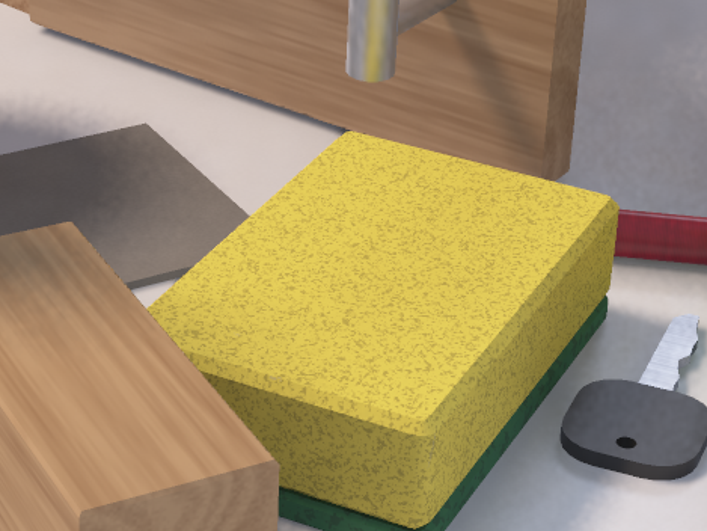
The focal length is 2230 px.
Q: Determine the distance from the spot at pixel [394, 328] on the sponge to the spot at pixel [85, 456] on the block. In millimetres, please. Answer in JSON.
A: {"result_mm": 87}
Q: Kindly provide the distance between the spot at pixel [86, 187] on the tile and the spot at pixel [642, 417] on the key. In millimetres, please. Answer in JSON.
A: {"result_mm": 148}
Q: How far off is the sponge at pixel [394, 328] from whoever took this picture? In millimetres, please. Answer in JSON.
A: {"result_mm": 412}
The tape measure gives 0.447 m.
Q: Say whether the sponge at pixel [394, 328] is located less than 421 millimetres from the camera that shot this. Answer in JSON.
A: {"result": false}
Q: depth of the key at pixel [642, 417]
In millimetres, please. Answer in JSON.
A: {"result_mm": 474}
